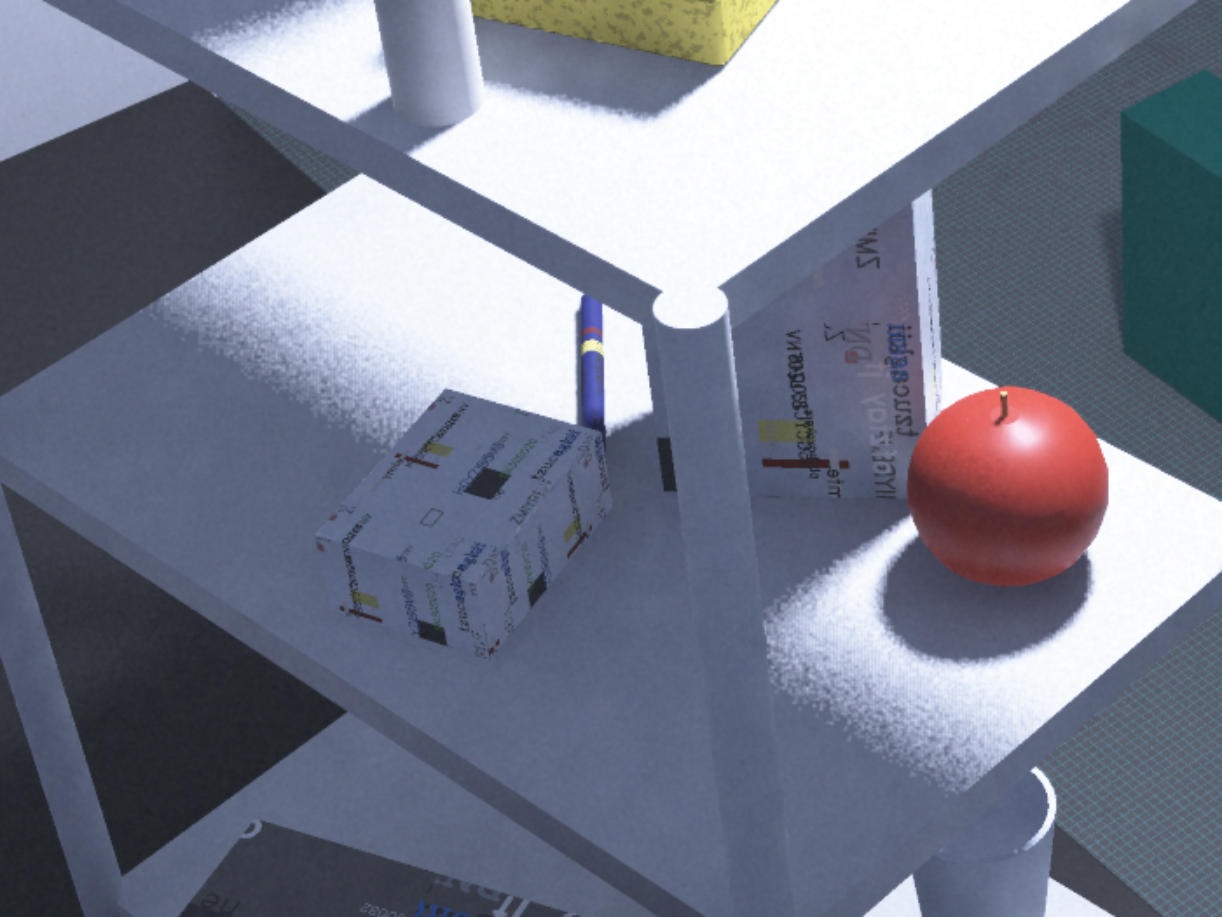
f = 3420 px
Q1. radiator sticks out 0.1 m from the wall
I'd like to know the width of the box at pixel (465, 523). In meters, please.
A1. 0.1

